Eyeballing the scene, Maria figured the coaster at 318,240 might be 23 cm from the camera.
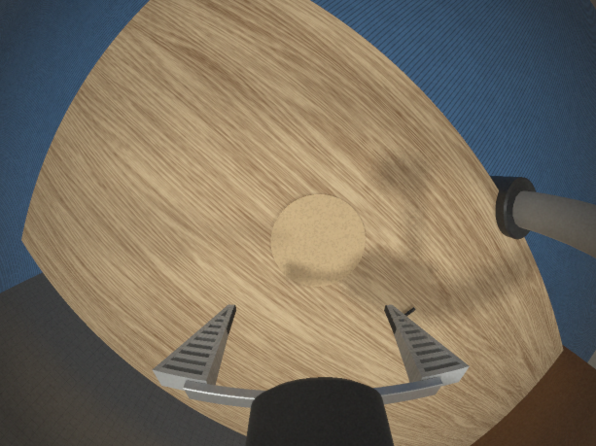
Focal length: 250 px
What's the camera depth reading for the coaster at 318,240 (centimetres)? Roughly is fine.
The distance between the lens and the coaster at 318,240 is 27 cm.
